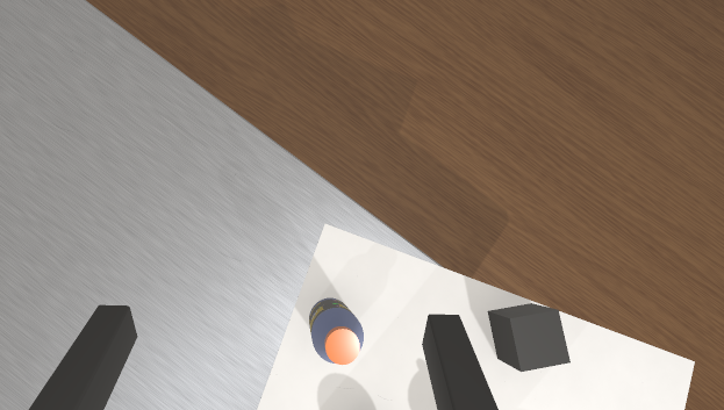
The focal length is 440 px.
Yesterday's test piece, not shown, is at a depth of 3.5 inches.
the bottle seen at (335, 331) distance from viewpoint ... 15.3 inches
